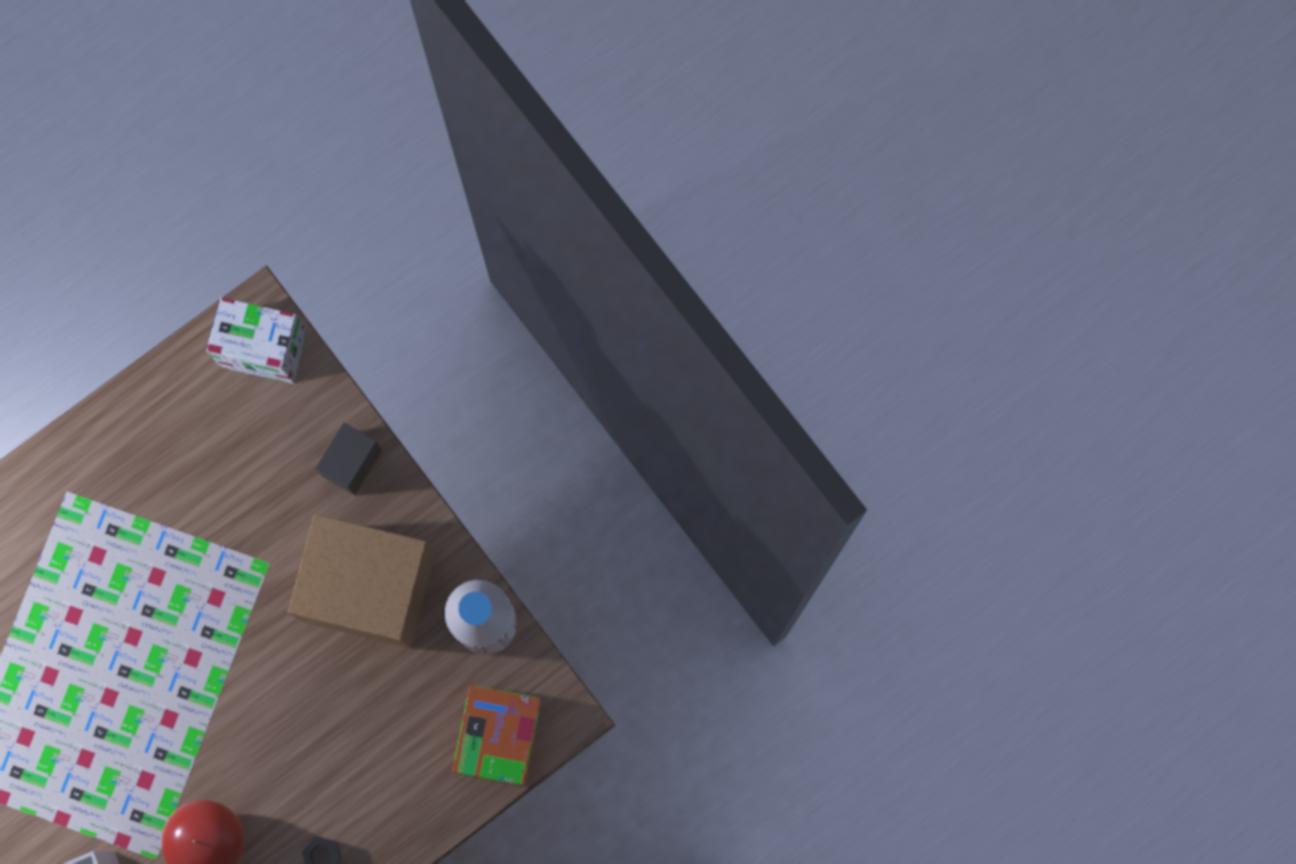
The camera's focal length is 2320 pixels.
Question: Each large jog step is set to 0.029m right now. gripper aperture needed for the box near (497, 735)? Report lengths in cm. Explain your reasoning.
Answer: Distance from the camera ≈ 217.2 cm
Edges: (460, 728), (532, 742)
Apparent size = √((532 - 460)² + (742 - 728)²) = 73 px
Physical size = distance from the camera × apparent size / focal length = 217.2 × 73 / 2320 = 6.8 cm
